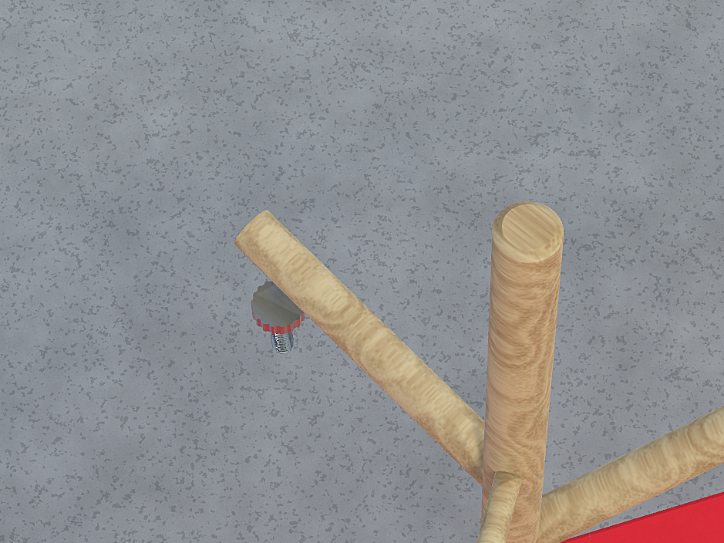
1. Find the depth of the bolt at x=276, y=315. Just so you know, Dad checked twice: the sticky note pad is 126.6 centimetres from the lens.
70.1 centimetres from the camera.
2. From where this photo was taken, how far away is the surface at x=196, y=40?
197.7 centimetres.
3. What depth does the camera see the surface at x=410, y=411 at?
I'd say 68.2 centimetres.
